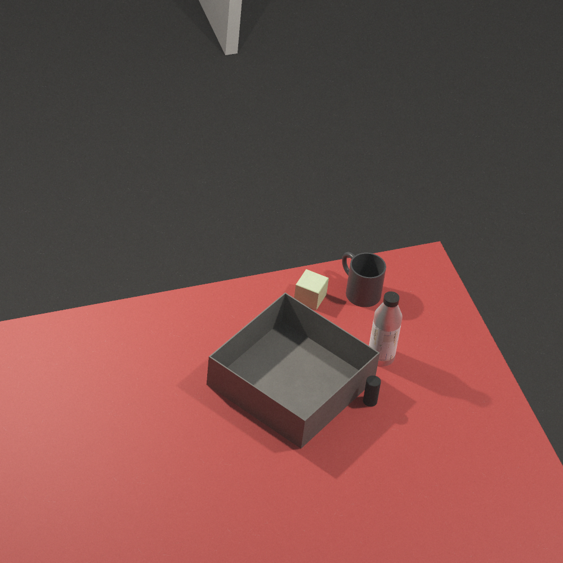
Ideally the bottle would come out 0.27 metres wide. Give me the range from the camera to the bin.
3.69 metres

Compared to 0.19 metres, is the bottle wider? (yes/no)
no

